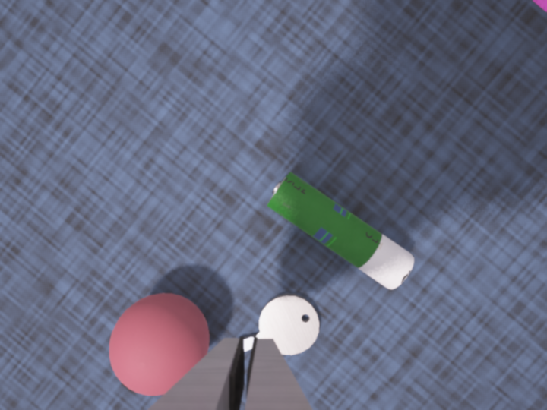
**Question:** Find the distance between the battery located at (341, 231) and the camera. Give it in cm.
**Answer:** 14.6

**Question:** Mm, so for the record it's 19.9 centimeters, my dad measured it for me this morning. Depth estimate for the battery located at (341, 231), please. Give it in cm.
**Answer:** 19.9

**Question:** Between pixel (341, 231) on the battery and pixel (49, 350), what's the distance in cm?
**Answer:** 20.6

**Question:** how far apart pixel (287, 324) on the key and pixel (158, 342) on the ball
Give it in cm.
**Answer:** 8

